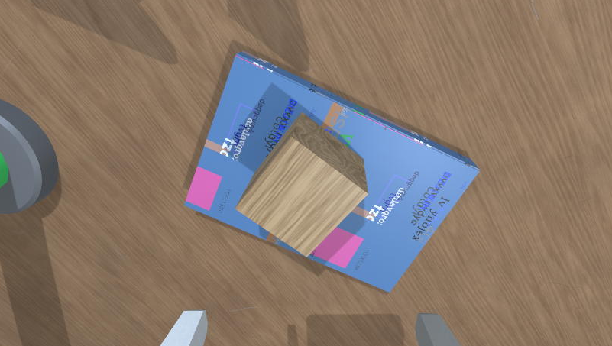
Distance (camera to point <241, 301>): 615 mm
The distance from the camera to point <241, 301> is 615 mm.
